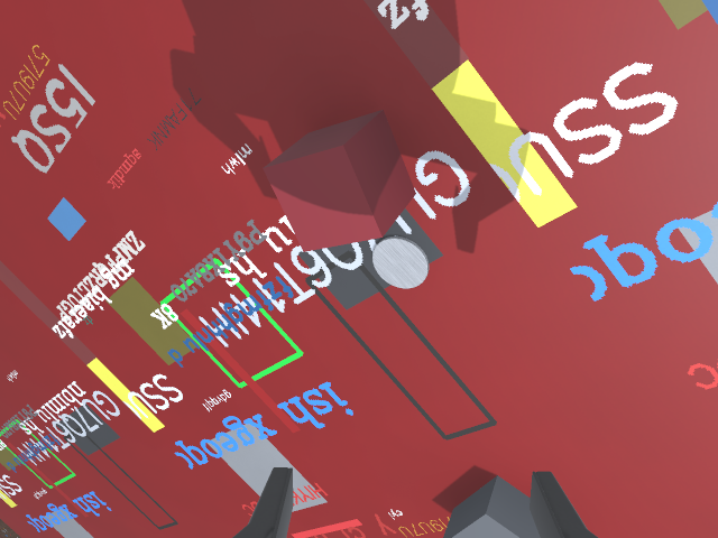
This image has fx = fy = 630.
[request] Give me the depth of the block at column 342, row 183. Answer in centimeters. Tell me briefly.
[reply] Approximately 20.3 centimetres.
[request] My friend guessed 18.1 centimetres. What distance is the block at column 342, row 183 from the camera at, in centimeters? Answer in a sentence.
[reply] The camera is 20.3 centimetres from the block at column 342, row 183.
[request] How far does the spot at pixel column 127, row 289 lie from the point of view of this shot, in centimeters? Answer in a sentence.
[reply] It's roughly 33.9 centimetres from the lens.
